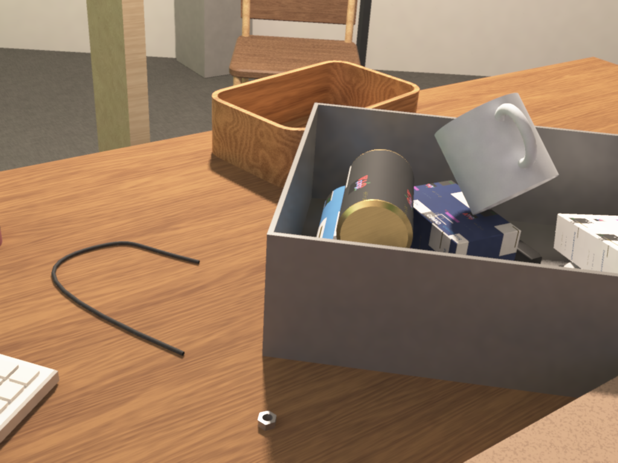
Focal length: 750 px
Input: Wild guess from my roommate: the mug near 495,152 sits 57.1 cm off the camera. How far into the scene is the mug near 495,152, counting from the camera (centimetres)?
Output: 67.6 cm
